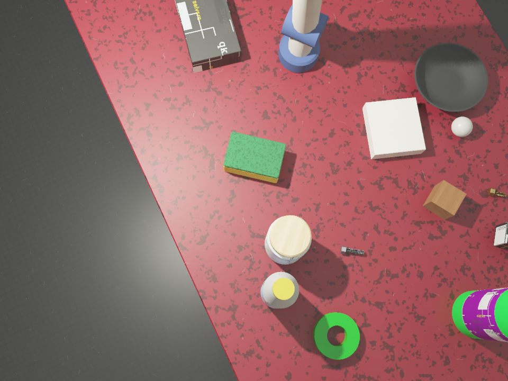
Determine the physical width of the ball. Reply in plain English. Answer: Approximately 34 mm.
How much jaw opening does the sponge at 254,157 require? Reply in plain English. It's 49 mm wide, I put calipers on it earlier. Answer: 49 mm, going by the figure you gave.
